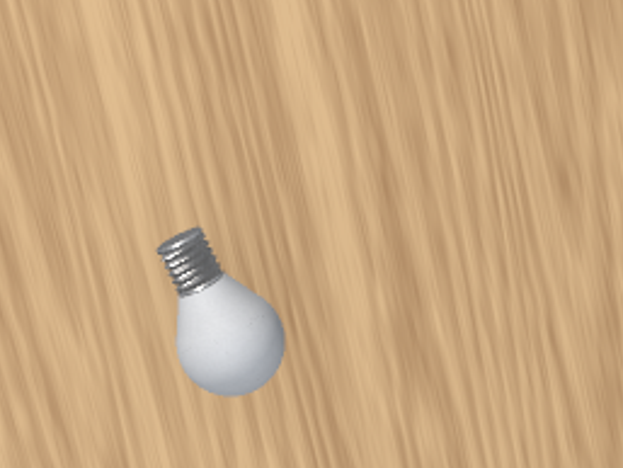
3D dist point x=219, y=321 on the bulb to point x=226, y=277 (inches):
0.5
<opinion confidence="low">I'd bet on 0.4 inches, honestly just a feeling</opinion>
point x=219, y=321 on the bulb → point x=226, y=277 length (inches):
0.5
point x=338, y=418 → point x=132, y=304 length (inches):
2.2
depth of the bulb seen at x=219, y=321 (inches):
15.1
